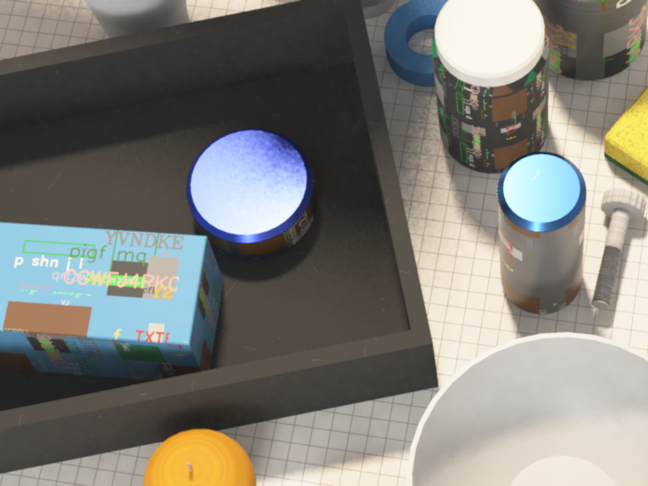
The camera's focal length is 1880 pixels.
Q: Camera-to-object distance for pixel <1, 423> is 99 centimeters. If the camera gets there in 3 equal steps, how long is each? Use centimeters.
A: 33 centimeters
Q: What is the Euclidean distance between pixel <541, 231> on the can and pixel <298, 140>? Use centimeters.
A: Approx. 21.2 centimeters
